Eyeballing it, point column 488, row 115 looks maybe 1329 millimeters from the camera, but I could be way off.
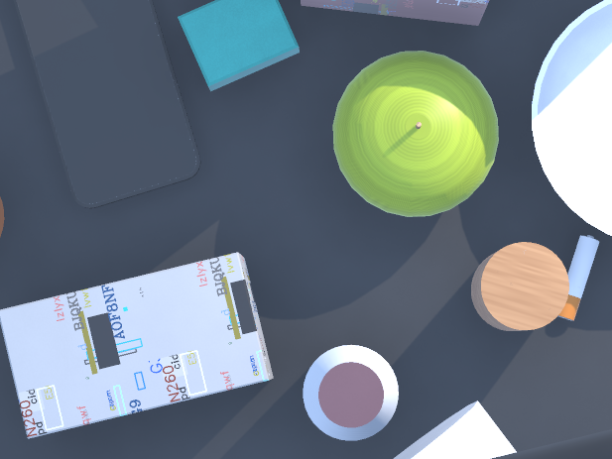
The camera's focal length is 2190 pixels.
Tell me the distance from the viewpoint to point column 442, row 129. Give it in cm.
107.4 cm
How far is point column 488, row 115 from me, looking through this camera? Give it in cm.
109.1 cm
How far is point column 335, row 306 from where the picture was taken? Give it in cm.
114.6 cm
